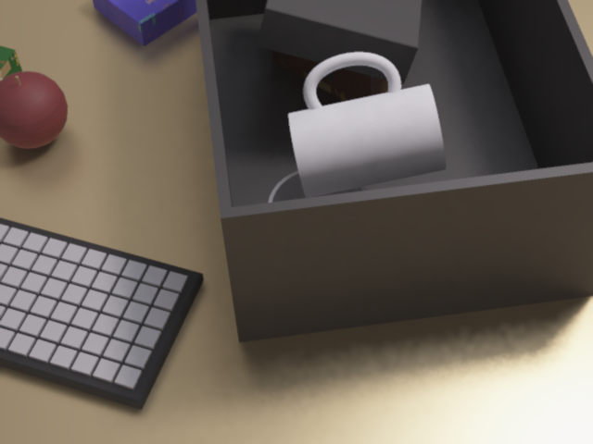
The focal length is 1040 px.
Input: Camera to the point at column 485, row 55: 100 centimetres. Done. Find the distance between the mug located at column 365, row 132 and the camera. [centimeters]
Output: That's 75.6 centimetres.
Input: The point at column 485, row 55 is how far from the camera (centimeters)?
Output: 100 centimetres from the camera.
